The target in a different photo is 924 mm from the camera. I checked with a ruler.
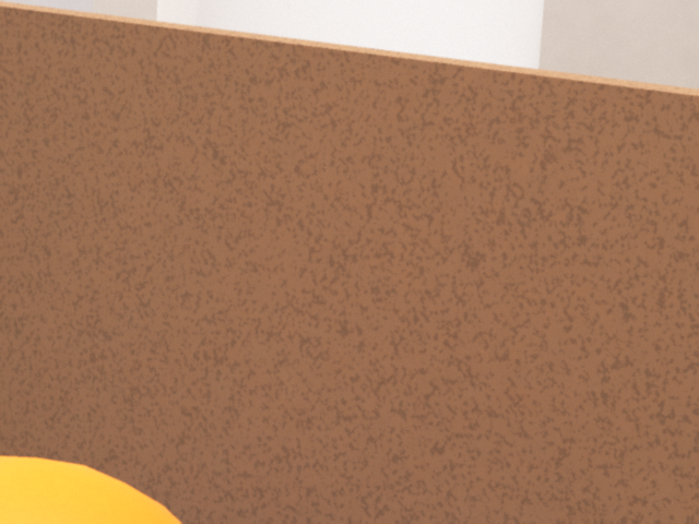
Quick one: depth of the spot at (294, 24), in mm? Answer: 417
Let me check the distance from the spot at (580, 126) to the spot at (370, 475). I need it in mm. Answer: 69
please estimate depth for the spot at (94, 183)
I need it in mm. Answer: 355
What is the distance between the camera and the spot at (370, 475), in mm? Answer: 317
